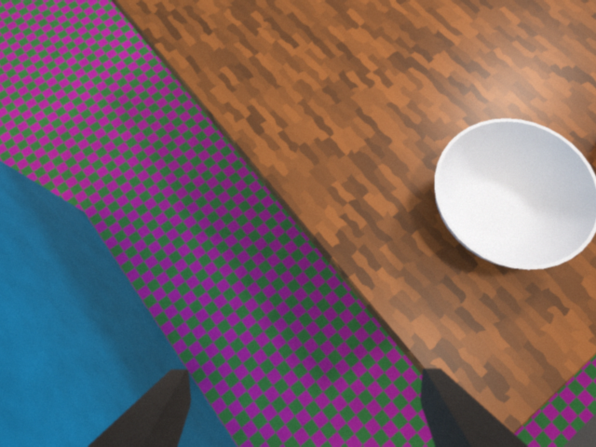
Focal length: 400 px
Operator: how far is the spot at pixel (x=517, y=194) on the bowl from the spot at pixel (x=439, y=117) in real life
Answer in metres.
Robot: 0.119 meters.
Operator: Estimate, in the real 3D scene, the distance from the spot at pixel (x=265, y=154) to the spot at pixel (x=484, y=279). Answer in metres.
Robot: 0.264 meters.
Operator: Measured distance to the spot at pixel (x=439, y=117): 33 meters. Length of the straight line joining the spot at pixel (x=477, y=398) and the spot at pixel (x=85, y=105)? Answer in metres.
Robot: 1.314 meters.
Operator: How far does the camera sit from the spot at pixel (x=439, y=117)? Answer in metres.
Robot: 33 meters can't be right. It looks like about 0.457 meters.
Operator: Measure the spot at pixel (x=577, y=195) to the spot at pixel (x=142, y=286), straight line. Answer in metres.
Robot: 0.984 meters.
